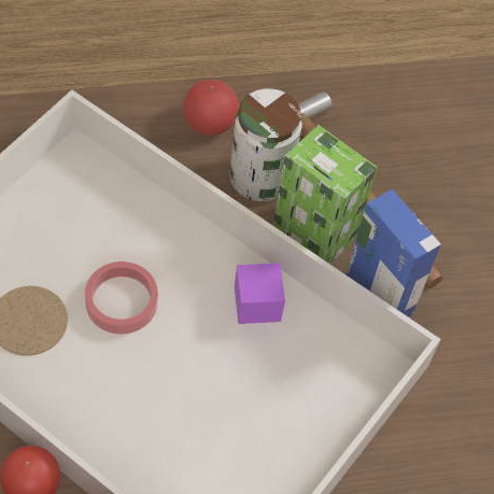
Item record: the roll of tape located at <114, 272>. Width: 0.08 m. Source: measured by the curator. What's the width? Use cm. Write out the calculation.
True span = 8.0 cm, as given
So the width is 8.0 cm.
